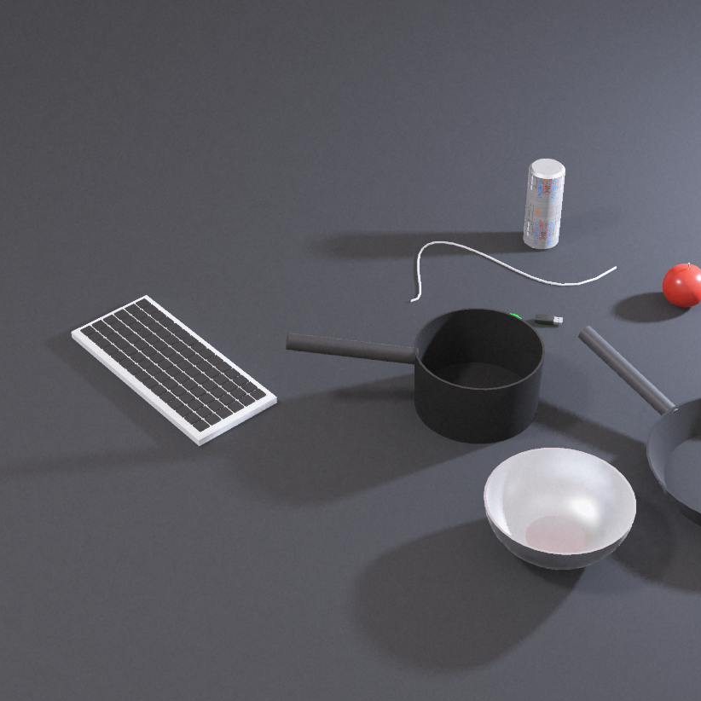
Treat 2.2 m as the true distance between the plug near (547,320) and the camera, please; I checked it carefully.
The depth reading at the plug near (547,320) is 2.2 m.
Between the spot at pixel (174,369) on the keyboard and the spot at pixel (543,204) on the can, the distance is 0.61 m.
